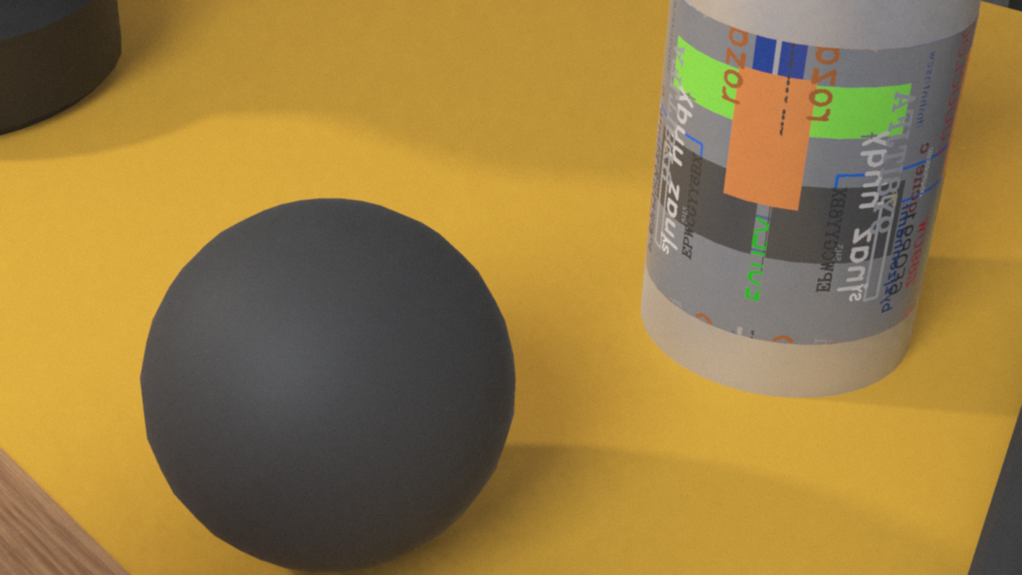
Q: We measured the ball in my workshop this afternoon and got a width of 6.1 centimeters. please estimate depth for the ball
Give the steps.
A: True span ≈ 6.1 cm (your figure)
Endpoints: (163, 474), (492, 296)
Apparent span = √((492 − 163)² + (474 − 296)²) = 374 px
Focal length ≈ 1560 px
Distance = focal length × true span / apparent span = 1560 × 6.1 / 374 = 25.4 cm
